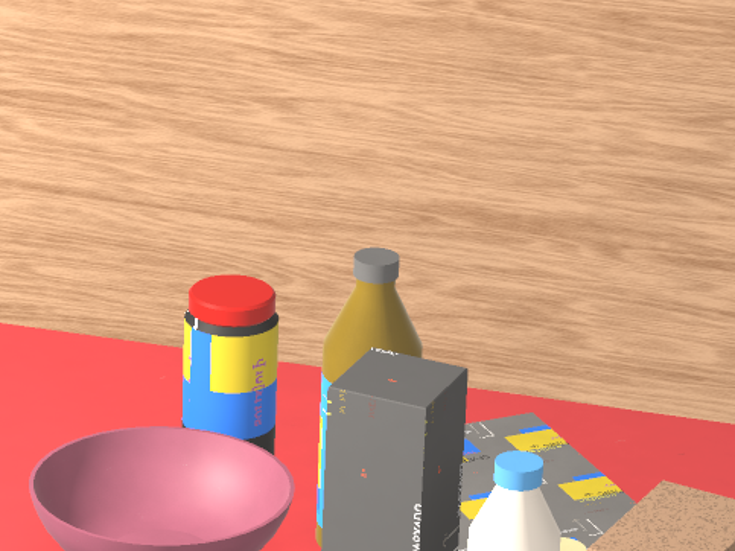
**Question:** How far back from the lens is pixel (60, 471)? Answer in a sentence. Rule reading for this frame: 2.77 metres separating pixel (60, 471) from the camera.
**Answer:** Seen from the camera, pixel (60, 471) lies at a depth of 2.77 metres.

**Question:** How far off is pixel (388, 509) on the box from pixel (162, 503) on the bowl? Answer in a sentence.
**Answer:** A straight line from pixel (162, 503) on the bowl to pixel (388, 509) on the box would be 0.31 metres long.

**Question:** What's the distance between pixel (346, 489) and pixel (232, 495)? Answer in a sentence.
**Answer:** Pixel (346, 489) and pixel (232, 495) are 0.26 metres apart.

